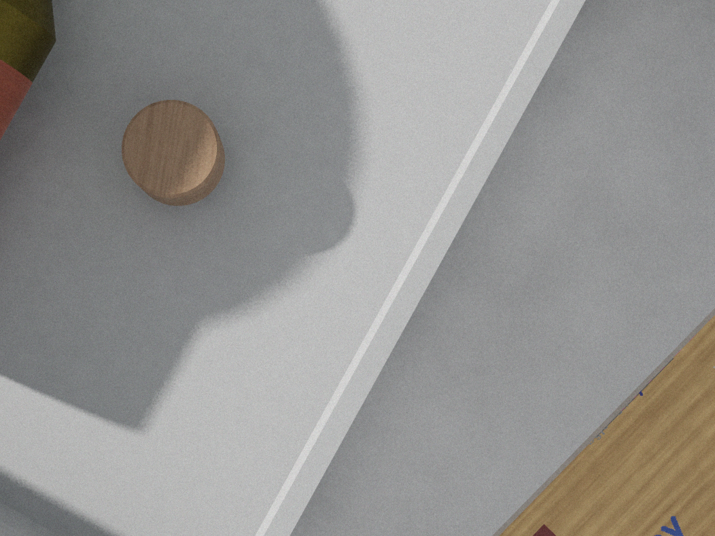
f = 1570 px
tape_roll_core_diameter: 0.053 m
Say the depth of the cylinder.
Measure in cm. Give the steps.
Actual size ≈ 3.1 cm
Endpoints: (129, 175), (217, 131)
Apparent size = √((217 - 129)² + (175 - 131)²) = 98 px
Depth = focal length × actual size / apparent size = 1570 × 3.1 / 98 = 49.7 cm
